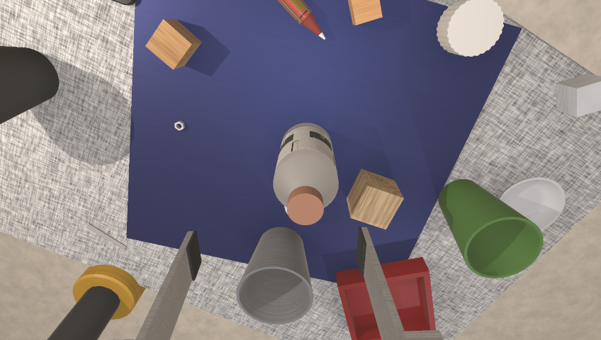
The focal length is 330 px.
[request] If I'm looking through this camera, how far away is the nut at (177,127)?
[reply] 38.7cm
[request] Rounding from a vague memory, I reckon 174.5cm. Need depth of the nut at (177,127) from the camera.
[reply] 38.7cm
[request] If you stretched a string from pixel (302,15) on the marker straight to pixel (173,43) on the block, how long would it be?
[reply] 12.9cm
